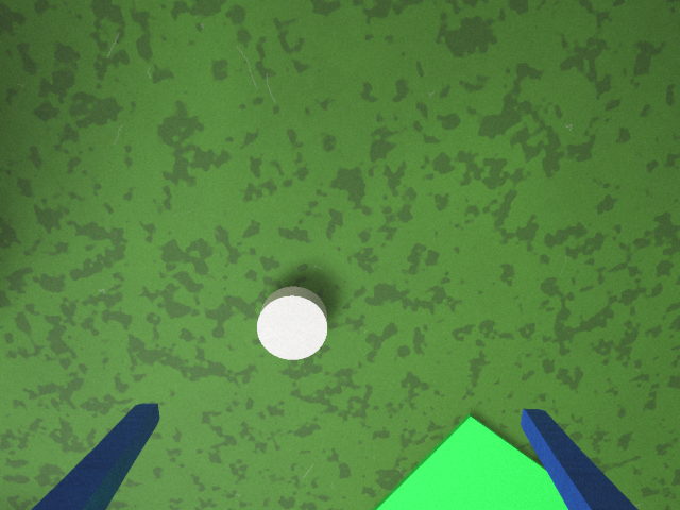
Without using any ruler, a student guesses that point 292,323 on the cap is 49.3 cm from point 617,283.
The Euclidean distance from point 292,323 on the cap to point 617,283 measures 14.1 cm.
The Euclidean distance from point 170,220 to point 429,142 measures 10.7 cm.
